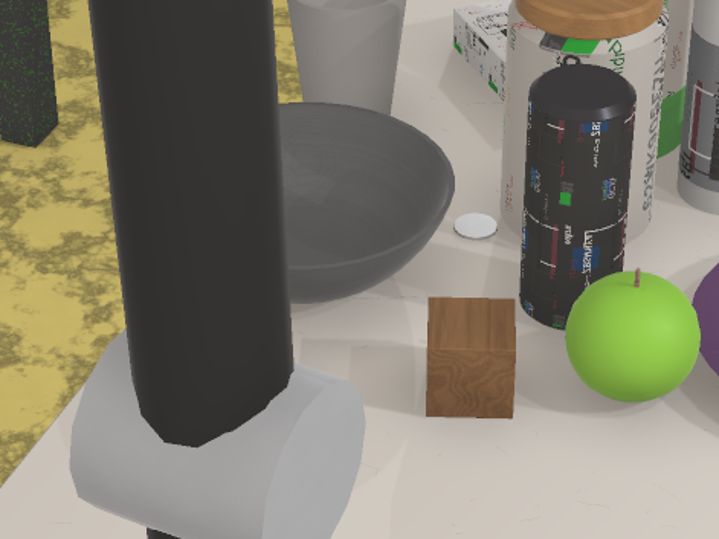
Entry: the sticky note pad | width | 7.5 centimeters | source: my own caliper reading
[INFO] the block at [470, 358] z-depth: 110.6 centimeters
